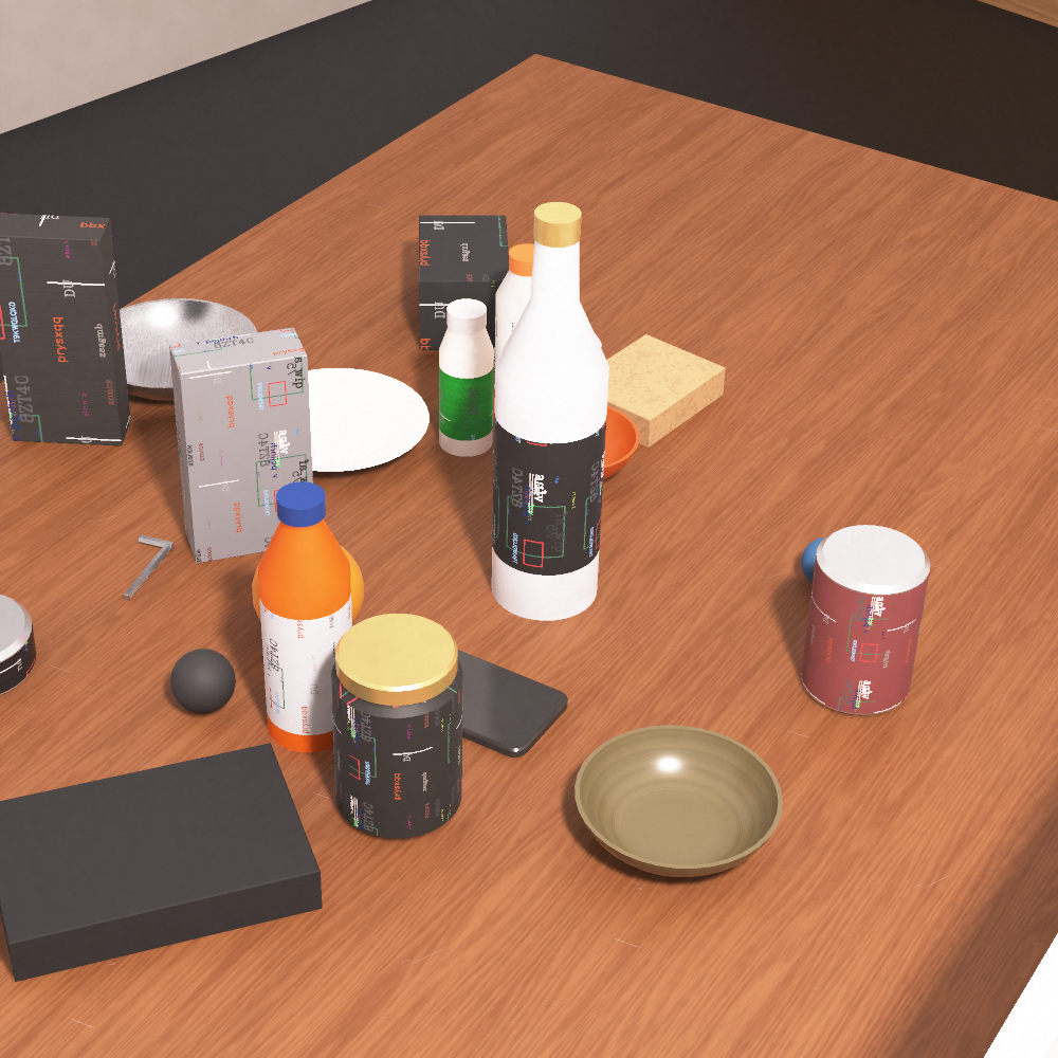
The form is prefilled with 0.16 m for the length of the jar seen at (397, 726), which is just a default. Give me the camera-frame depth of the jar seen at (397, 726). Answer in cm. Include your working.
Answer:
True size ≈ 13.8 cm
Edge pixels: (397, 614), (397, 837)
Size in pixels = 837 - 614 = 223 px
Focal length ≈ 2120 px
Depth = focal length · true size / size in pixels = 2120 · 13.8 / 223 = 131.2 cm
